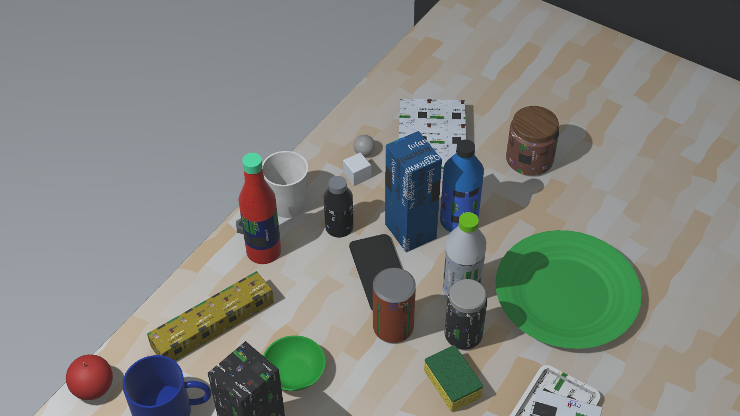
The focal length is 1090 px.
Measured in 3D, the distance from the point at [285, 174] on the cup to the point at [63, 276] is 1.2 metres.
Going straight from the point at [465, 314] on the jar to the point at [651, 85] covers 0.7 metres.
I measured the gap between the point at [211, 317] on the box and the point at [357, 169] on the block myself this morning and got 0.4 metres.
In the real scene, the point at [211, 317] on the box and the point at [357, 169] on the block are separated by 0.4 metres, point to point.
